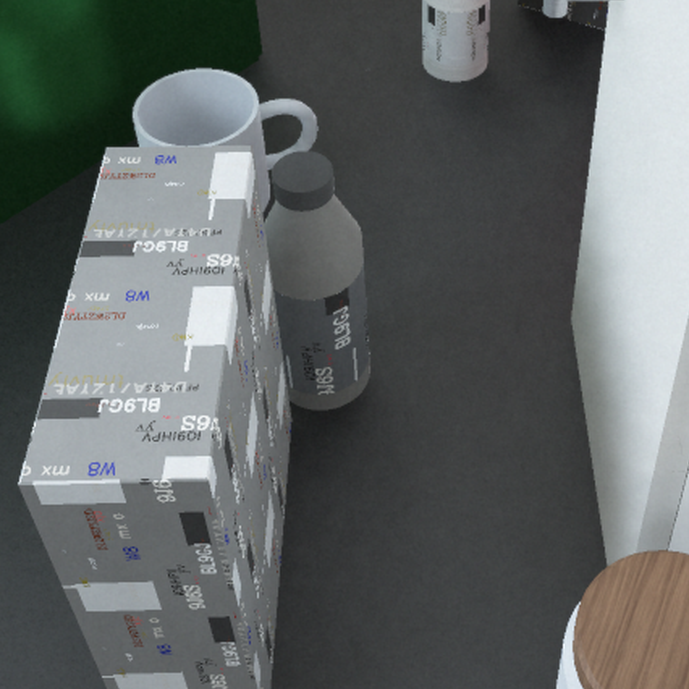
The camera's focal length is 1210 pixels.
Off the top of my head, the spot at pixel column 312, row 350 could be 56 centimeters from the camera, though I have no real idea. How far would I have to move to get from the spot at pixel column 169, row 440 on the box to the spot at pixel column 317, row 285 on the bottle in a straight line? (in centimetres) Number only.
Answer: 19.6
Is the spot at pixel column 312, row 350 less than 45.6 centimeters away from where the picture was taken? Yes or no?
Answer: no
